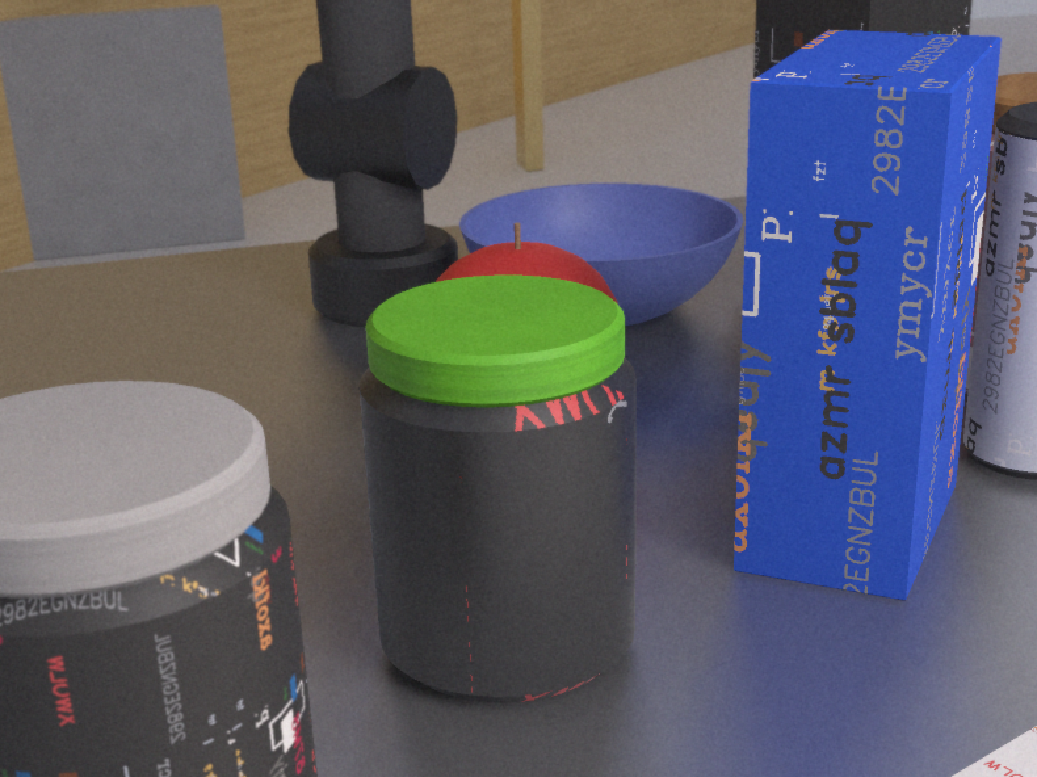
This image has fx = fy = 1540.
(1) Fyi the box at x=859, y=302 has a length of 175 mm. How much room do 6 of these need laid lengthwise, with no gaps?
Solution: That would be 1050 mm.
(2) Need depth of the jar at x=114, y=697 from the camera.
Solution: It's 269 mm away.
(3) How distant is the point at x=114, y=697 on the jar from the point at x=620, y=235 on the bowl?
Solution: 551 mm
